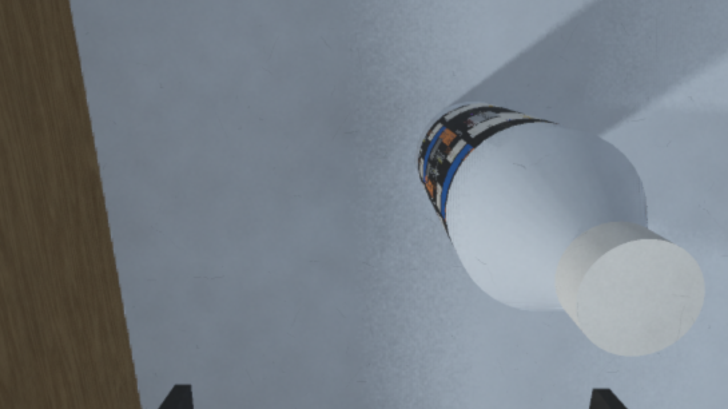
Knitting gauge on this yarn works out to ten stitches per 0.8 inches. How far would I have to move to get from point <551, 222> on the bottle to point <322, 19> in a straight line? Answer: 7.4 inches
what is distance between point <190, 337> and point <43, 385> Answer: 19.5 inches
